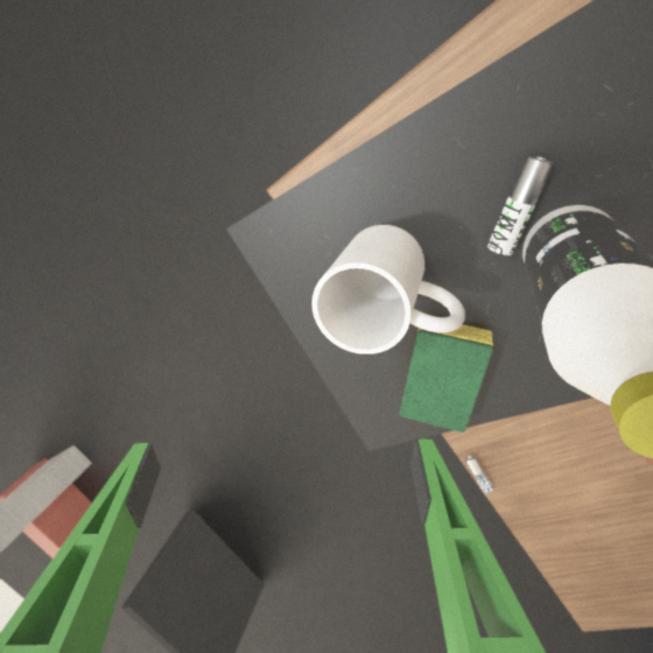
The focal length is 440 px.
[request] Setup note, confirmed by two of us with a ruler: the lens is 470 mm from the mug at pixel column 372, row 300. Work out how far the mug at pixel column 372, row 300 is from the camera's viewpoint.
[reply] The mug at pixel column 372, row 300 has a depth from the camera of 470 mm.
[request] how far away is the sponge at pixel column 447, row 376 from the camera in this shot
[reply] The camera sees the sponge at pixel column 447, row 376 at a depth of 458 mm.
